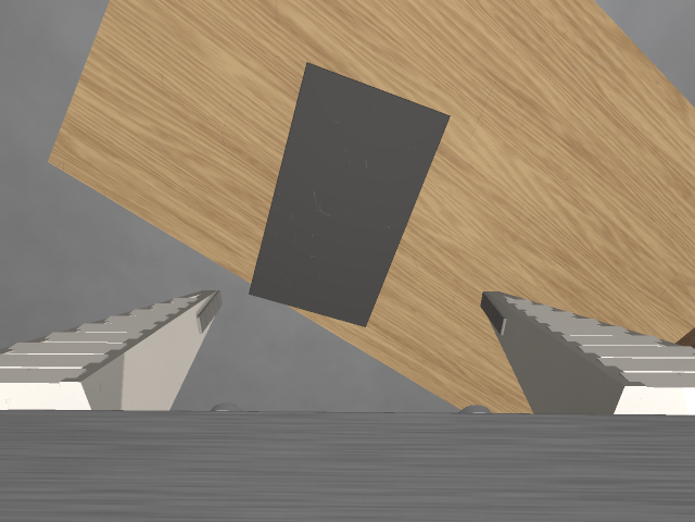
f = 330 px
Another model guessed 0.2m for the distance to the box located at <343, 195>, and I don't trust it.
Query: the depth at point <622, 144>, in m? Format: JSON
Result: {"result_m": 0.325}
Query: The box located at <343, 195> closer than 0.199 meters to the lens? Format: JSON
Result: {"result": false}
